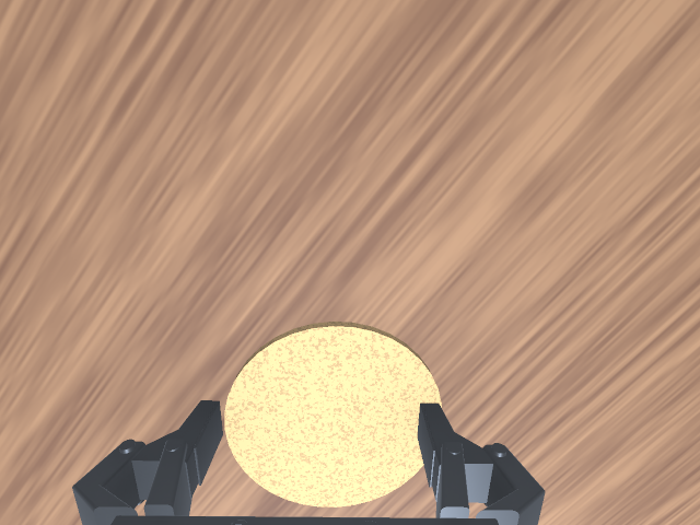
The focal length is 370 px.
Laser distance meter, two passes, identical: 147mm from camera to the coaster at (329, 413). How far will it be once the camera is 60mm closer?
It works out to 87mm.
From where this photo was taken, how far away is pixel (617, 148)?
126mm from the camera.
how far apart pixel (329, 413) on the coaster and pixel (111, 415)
88mm
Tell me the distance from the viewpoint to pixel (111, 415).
Depth: 147mm.
